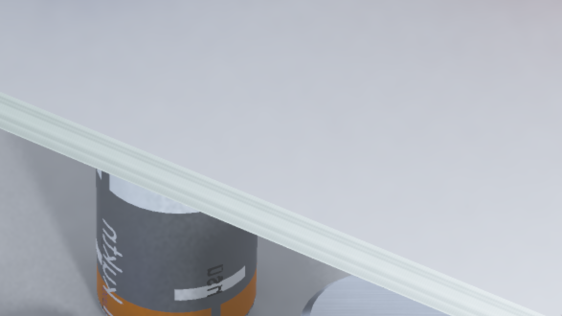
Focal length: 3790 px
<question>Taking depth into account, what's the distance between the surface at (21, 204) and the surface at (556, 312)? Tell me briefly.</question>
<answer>~540mm</answer>
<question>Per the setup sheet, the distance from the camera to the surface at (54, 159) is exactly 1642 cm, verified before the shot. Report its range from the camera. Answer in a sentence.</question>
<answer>I think there's been a mix-up: it looks like 1642mm, not 1642 cm.</answer>
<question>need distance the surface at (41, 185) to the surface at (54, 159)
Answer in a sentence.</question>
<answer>It comes to 18mm.</answer>
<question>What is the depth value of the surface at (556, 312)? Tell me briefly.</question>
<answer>Approximately 1114mm.</answer>
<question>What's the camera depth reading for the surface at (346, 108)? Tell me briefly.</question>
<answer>1186mm, roughly.</answer>
